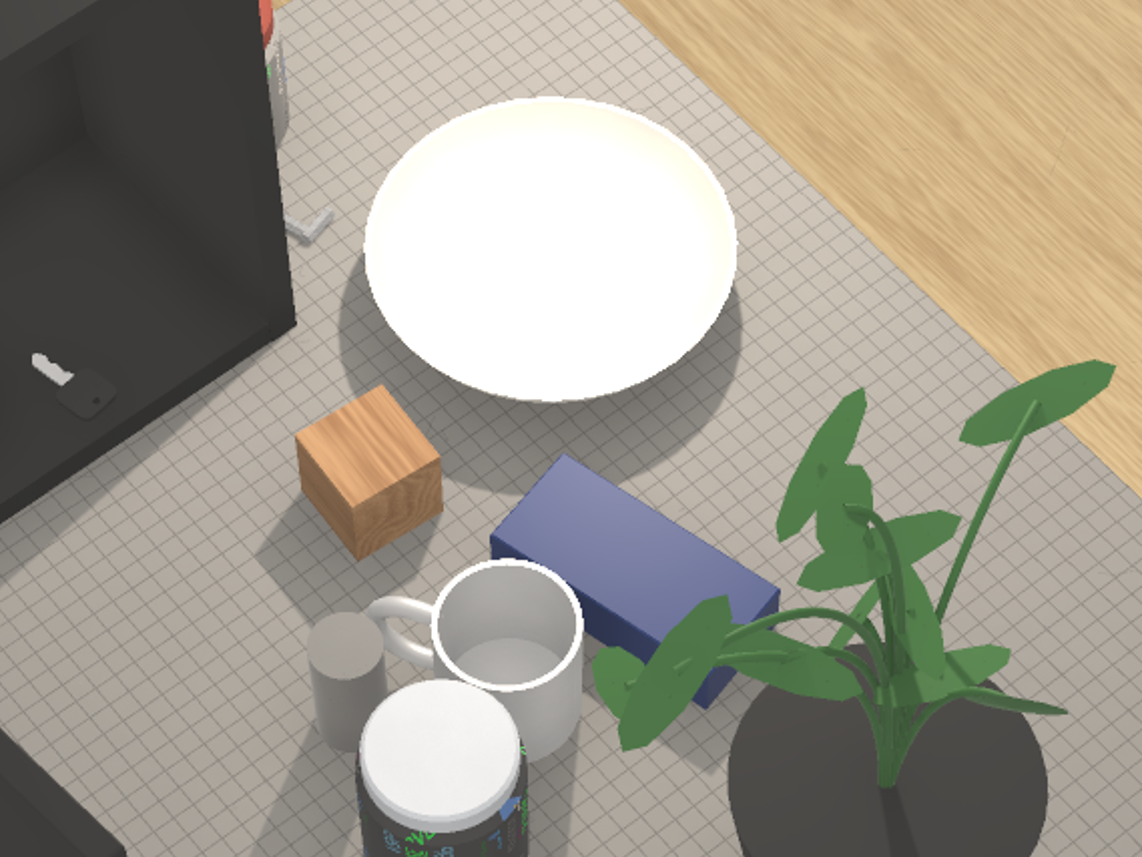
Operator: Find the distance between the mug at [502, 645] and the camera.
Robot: 1.64 metres
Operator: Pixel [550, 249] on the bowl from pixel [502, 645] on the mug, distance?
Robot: 0.24 metres
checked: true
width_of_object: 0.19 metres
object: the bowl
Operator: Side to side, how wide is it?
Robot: 0.19 metres
